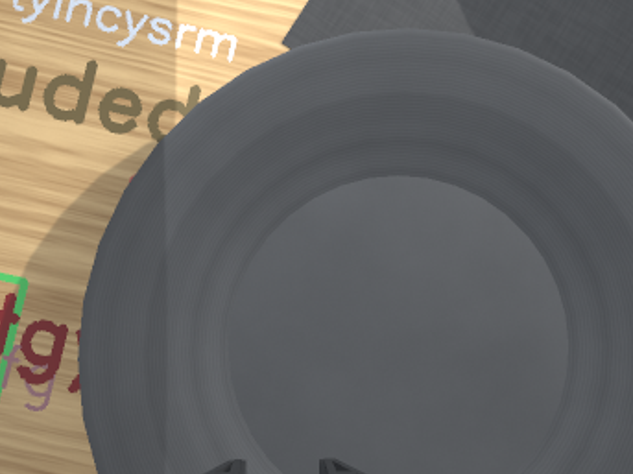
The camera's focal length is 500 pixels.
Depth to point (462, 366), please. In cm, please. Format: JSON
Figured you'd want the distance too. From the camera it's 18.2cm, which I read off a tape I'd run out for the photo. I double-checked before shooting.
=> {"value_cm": 18.2}
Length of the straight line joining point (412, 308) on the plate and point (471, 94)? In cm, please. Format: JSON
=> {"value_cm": 7.7}
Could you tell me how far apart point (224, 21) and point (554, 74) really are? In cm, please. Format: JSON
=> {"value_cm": 11.7}
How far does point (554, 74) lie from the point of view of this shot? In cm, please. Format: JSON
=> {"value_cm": 17.4}
